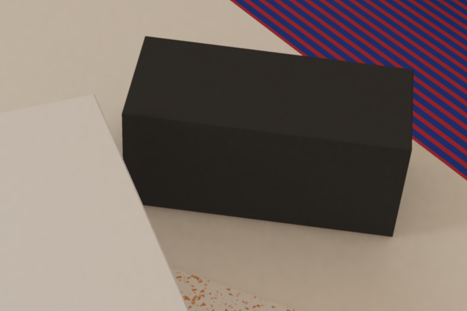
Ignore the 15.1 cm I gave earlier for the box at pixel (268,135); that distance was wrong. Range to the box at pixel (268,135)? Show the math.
Real size ≈ 13.4 cm
Endpoints: (121, 117), (410, 154)
Size in pixels = √((410 − 121)² + (154 − 117)²) = 291 px
Focal length ≈ 1140 px
Depth = focal length × real size / size in pixels = 1140 × 13.4 / 291 = 52.5 cm
